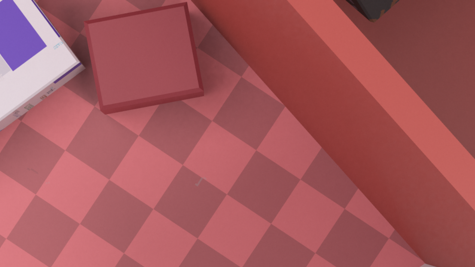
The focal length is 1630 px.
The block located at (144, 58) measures 36 mm across.
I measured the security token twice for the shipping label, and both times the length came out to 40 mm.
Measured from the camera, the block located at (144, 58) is 560 mm away.
